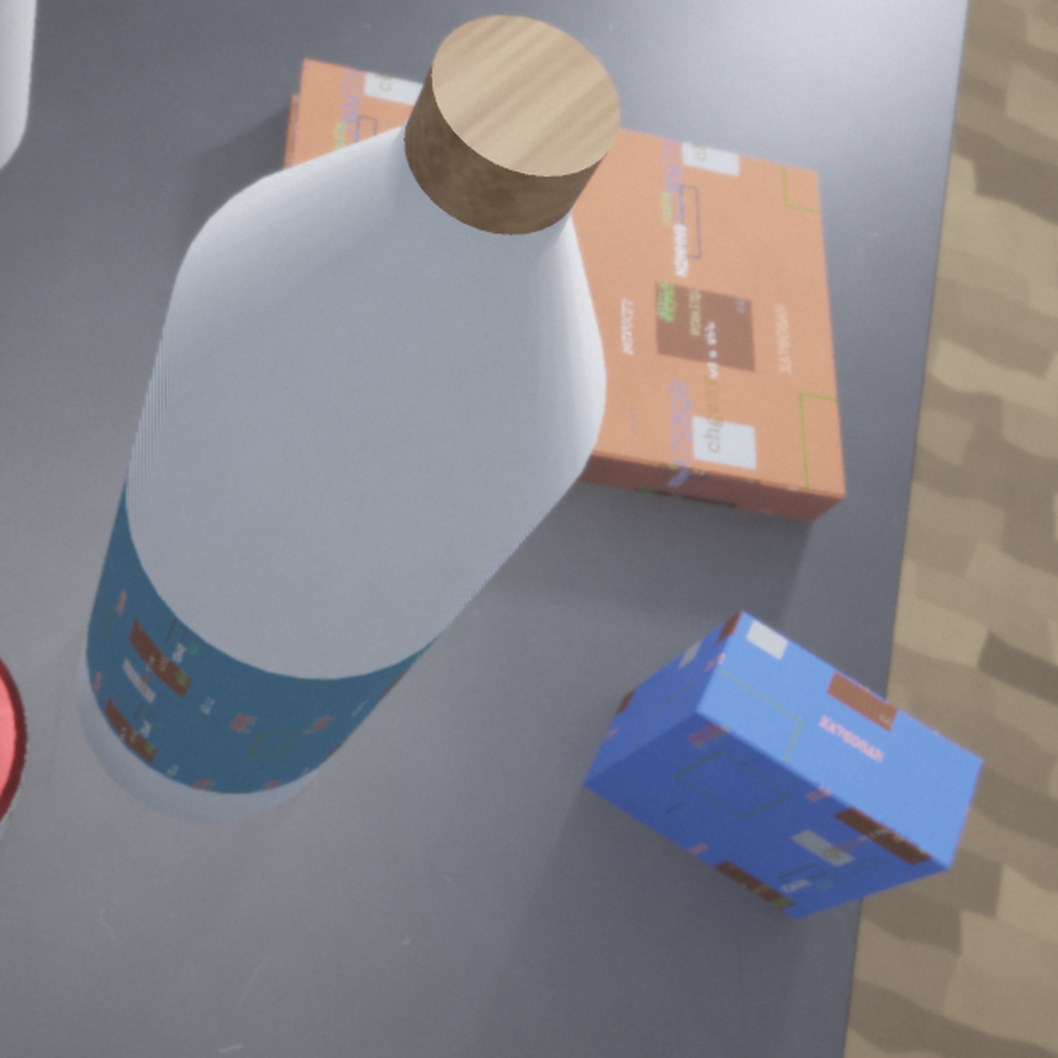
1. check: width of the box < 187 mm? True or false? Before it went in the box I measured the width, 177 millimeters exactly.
True.
